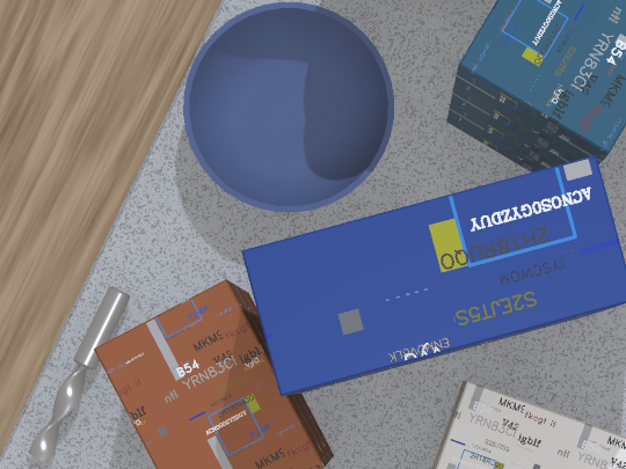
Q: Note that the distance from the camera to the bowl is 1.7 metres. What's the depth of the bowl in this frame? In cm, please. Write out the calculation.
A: Distance = 170.0 cm (from the question)
There's nothing to calculate: the depth is 170.0 cm.
